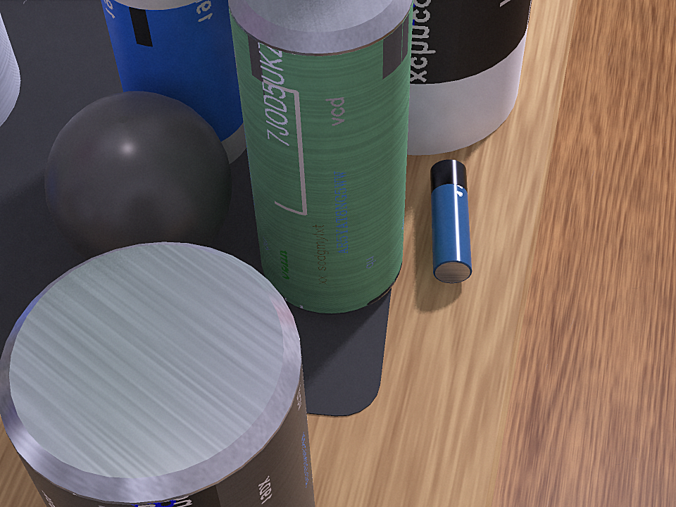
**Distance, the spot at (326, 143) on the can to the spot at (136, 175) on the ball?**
Roughly 7.5 centimeters in a straight line.

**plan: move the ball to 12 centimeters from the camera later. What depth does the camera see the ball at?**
Roughly 36.6 centimeters.

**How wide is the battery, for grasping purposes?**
I'd say 1.4 centimeters.

